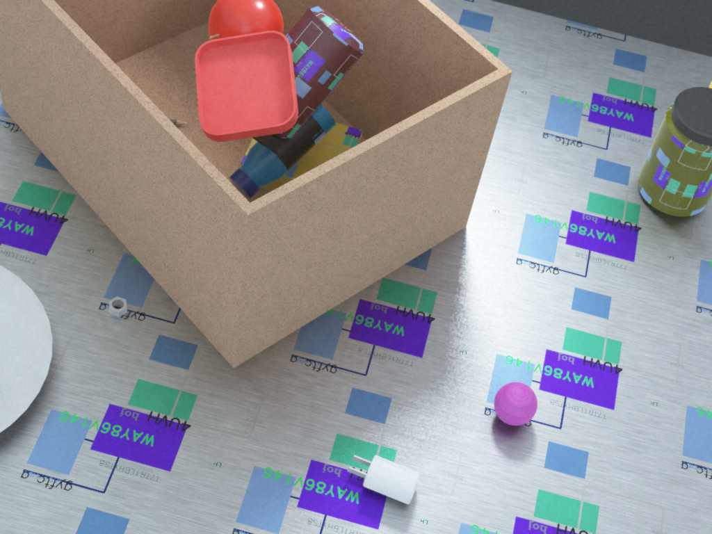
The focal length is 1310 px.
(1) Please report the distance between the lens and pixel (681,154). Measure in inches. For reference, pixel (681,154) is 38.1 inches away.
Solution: 38.1 inches
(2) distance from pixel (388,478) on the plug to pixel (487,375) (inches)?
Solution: 4.8 inches
